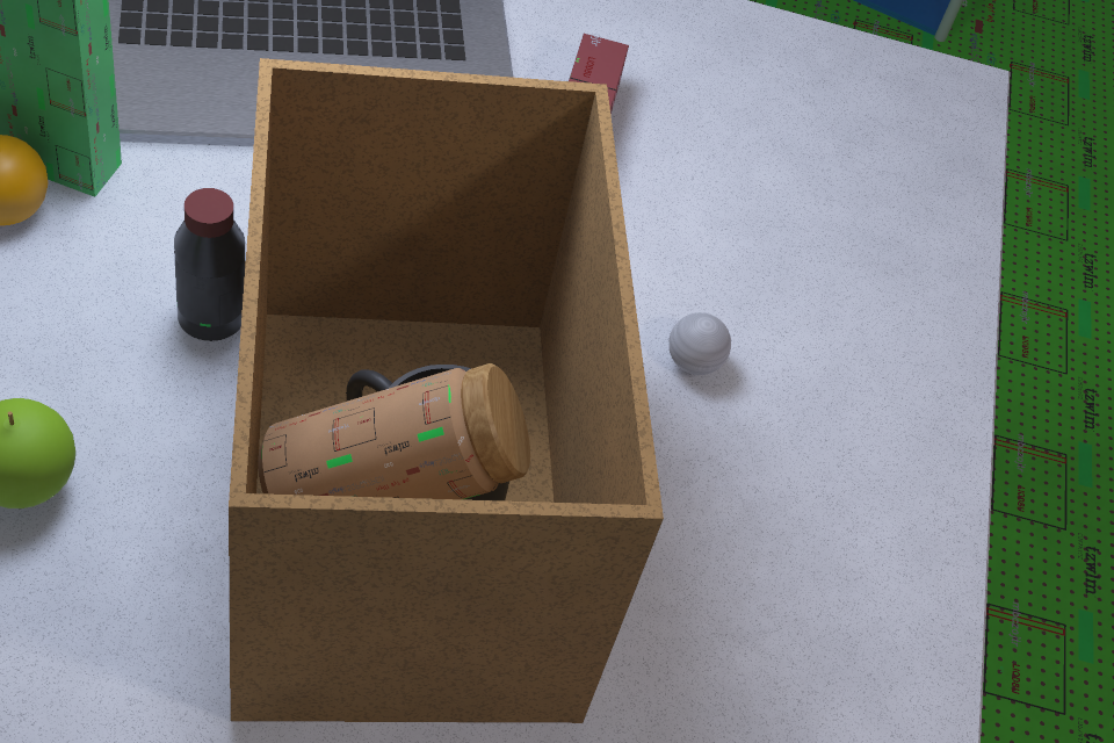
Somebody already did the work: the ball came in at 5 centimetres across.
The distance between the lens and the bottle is 117 centimetres.
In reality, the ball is 5 centimetres wide.
